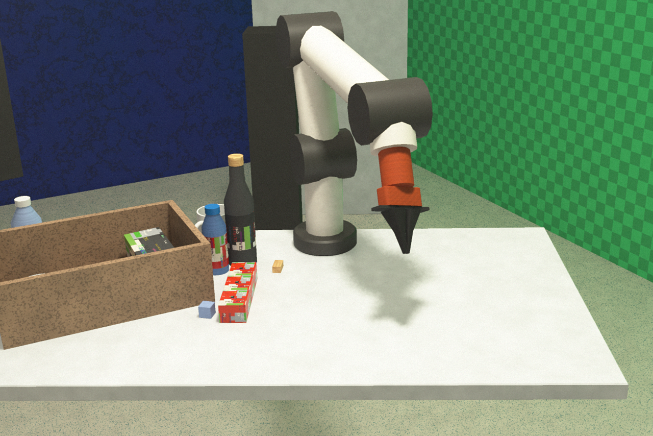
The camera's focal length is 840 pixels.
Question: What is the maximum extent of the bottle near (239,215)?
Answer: The longest visible dimension of the bottle near (239,215) is 0.7 ft.

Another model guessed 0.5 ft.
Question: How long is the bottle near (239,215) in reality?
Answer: The overall length of the bottle near (239,215) works out to 0.7 ft.

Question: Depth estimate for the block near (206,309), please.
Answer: Along the camera's viewing axis, the block near (206,309) is 5 ft out.

